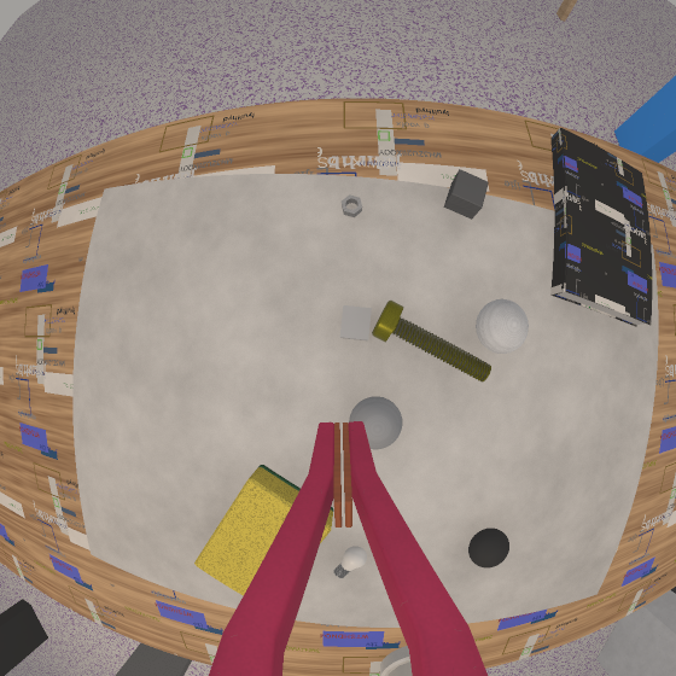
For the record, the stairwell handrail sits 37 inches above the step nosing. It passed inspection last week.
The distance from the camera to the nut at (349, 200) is 10.3 inches.
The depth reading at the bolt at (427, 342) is 9.4 inches.
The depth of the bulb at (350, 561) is 9.2 inches.
